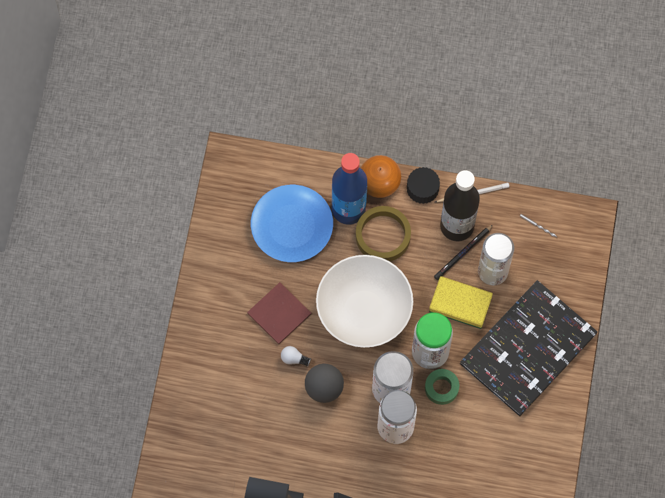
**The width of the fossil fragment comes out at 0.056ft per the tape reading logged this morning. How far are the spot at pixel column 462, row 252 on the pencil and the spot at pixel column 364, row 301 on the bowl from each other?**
0.6ft

